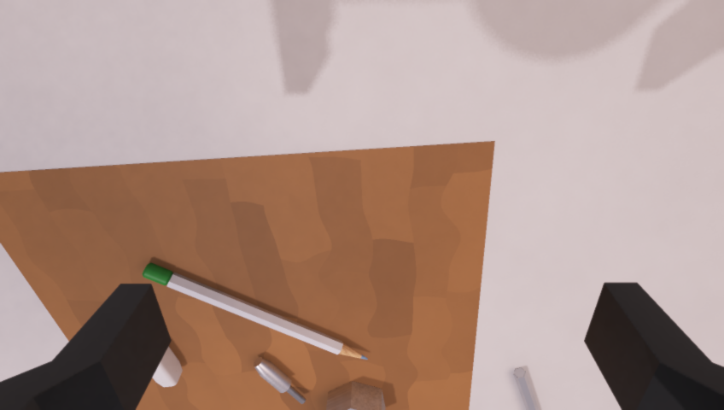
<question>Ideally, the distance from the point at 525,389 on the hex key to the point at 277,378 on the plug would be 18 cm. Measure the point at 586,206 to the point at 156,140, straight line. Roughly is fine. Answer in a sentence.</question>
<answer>My estimate is 18 cm.</answer>
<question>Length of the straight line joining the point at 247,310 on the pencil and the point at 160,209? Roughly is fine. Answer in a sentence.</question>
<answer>That's roughly 6 cm.</answer>
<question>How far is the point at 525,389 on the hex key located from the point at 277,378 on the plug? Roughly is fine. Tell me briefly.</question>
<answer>Just about 14 cm.</answer>
